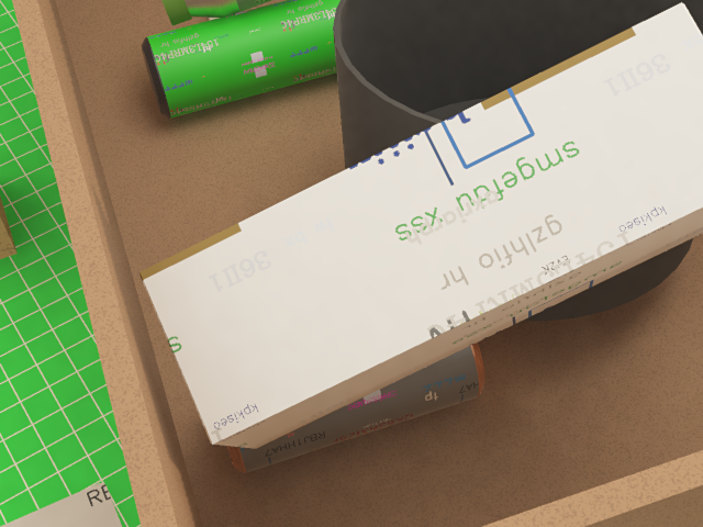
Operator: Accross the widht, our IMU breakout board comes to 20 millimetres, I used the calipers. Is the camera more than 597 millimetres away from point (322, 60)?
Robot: Yes
